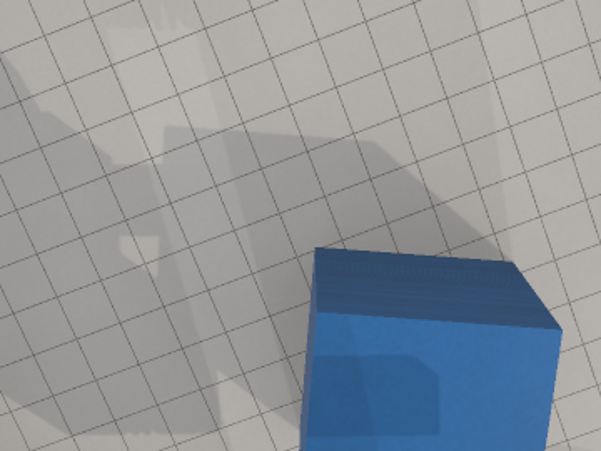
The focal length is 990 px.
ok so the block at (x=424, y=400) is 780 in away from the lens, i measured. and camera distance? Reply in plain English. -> It looks closer to 5.4 in, so I'd double-check that 780 in.
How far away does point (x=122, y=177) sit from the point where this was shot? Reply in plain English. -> Roughly 6.4 in.
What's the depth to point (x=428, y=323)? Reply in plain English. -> It's 5.2 in away.
